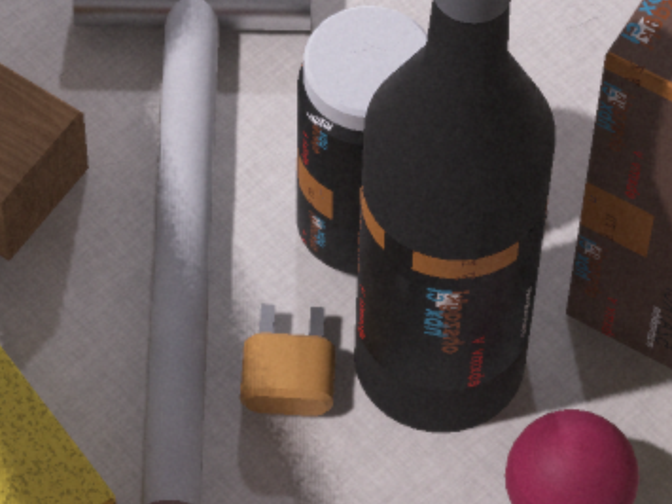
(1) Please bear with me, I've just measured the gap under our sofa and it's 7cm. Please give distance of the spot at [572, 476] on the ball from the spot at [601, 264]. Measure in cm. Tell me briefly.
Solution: Around 10cm, point to point.
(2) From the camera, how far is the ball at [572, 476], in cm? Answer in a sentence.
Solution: The depth is 140cm.
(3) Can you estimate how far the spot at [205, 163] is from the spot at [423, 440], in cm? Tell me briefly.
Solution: Looks like 16cm.
